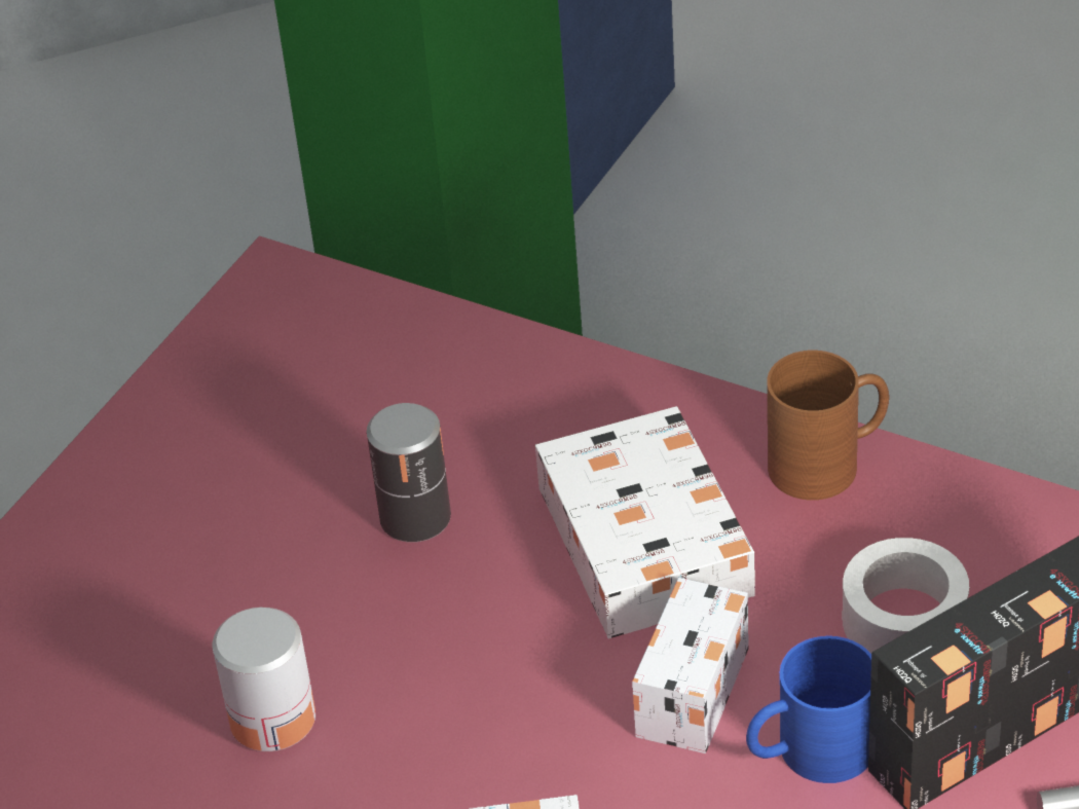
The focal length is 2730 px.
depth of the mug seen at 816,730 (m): 2.26
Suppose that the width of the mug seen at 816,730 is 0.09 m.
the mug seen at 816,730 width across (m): 0.09
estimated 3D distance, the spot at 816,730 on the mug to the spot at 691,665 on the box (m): 0.13
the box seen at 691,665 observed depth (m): 2.35
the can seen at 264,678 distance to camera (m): 2.32
